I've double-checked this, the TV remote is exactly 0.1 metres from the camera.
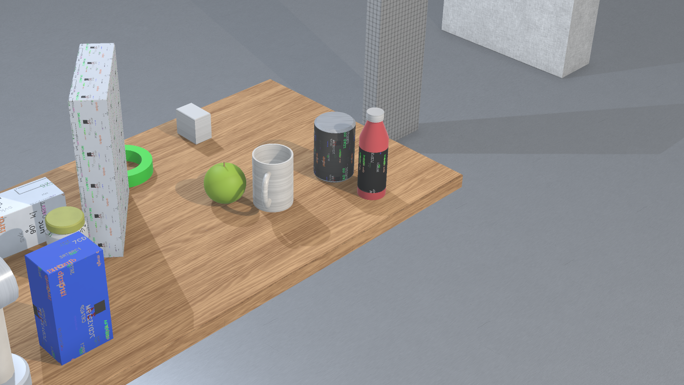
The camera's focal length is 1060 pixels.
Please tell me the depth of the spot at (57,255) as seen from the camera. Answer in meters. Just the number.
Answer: 1.44
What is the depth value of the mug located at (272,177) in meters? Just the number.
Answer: 1.79
